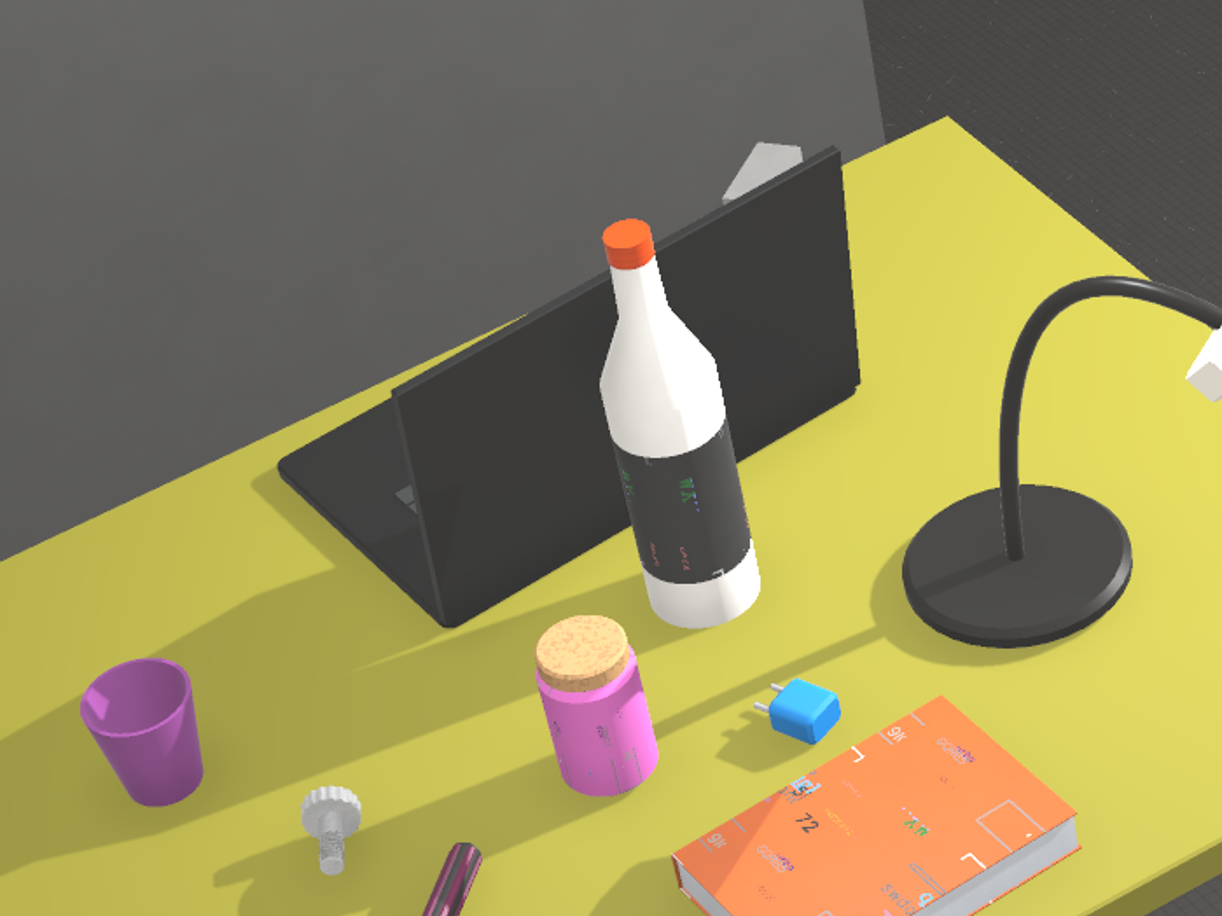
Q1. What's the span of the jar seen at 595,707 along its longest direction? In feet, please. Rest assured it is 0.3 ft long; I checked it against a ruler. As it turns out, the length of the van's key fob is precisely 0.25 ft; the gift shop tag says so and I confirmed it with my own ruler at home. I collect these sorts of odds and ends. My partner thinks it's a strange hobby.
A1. 0.3 ft.

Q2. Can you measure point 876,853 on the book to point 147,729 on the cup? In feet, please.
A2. It comes to 1.2 ft.

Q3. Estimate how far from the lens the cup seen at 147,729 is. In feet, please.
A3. That's 6 ft.

